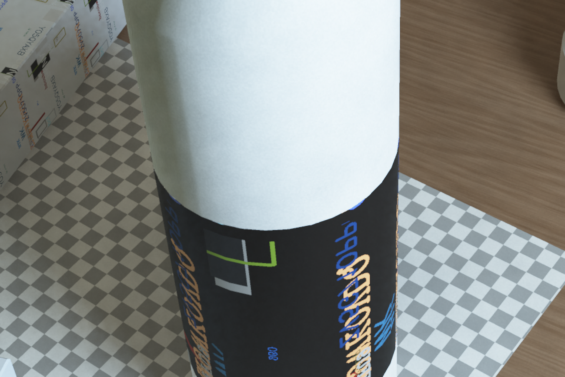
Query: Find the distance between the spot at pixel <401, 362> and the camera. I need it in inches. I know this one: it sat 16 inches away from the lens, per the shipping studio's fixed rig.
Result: Based on your figure, 16 inches.
